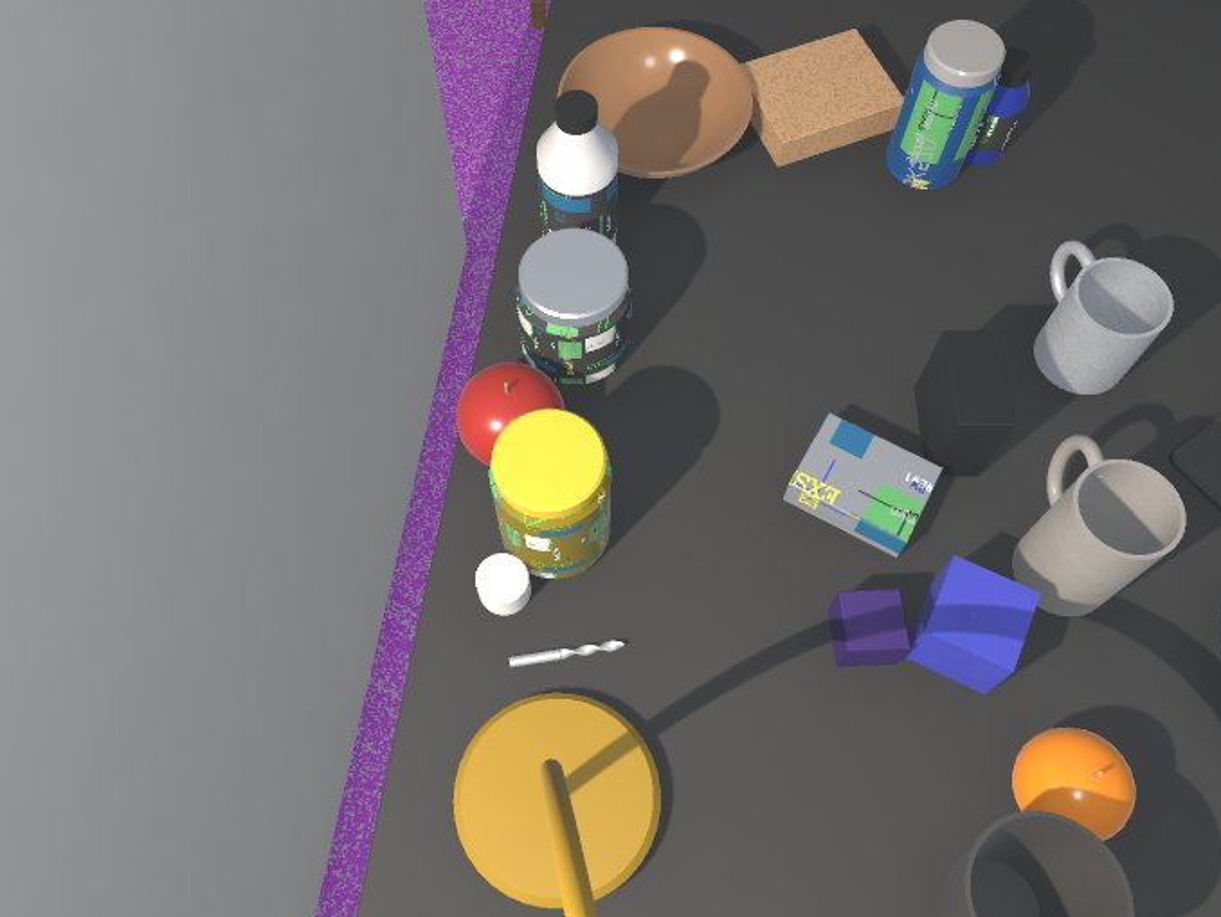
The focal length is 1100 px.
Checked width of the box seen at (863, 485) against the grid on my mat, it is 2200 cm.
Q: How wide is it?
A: That 2200 cm doesn't fit this picture. I'd estimate 8.7 cm.
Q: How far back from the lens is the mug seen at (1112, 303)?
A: Approx. 82.9 cm
